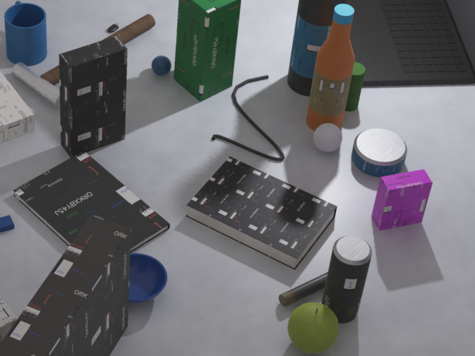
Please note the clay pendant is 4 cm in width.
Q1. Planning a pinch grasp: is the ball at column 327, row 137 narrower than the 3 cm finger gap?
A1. No.

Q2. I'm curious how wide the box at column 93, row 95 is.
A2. About 11 cm.

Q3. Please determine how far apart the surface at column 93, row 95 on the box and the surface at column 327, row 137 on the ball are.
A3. About 38 cm.

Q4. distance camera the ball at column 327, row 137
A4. About 198 cm.

